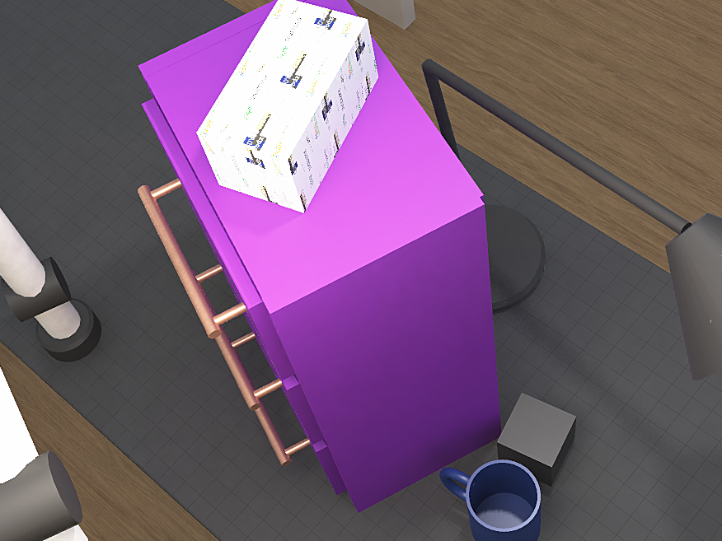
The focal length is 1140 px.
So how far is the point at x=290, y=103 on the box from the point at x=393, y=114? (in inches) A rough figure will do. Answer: 4 inches
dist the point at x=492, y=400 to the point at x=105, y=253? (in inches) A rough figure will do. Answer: 21 inches
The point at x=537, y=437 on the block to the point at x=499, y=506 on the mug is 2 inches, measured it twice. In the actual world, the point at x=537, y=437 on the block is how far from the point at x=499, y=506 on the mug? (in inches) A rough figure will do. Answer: 2 inches
